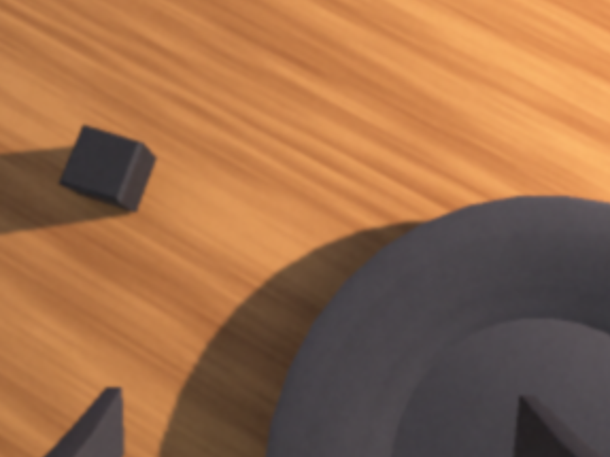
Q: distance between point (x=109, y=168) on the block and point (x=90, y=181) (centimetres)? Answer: Approximately 0.7 centimeters.
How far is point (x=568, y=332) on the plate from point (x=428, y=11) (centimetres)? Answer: ~13.2 centimeters
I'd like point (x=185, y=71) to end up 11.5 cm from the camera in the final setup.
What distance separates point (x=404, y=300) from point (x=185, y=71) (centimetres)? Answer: About 11.9 centimeters.
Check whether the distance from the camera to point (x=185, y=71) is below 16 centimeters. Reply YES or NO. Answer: NO
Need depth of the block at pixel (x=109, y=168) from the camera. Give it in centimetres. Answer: The depth is 16.1 centimeters.
